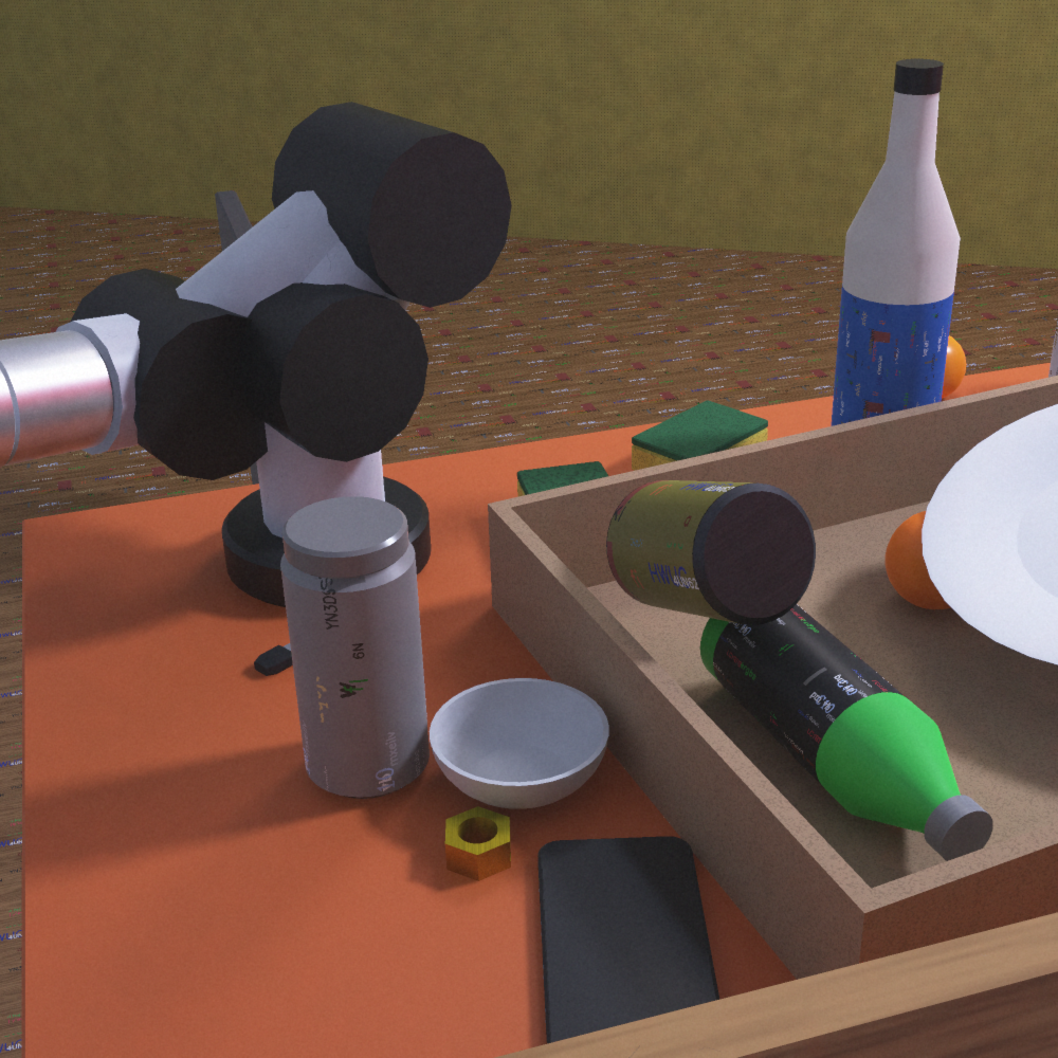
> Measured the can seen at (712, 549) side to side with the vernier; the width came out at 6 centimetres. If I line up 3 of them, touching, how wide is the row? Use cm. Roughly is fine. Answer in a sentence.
It works out to 18 centimetres.
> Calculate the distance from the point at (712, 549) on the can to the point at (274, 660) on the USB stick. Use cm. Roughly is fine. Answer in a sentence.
It comes to 24 centimetres.
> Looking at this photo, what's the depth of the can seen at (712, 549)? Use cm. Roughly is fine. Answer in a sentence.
The camera is 63 centimetres from the can seen at (712, 549).
